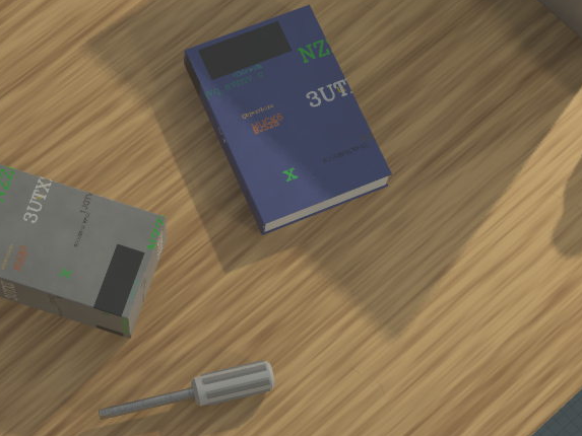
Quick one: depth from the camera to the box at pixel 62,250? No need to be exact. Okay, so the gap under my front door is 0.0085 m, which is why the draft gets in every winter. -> 1.5 m
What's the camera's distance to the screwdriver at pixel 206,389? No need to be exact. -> 1.5 m
